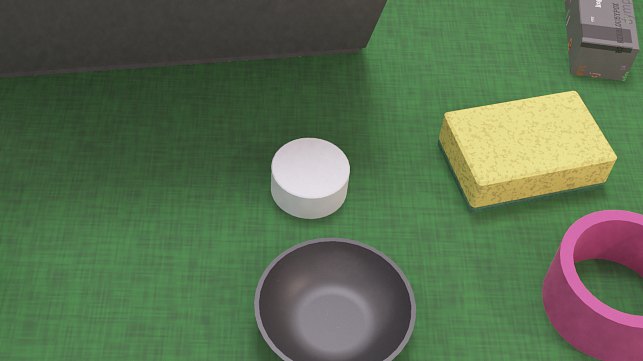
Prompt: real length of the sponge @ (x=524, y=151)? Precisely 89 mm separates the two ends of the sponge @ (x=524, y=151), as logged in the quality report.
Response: 89 mm

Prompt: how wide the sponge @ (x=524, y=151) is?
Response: around 59 mm

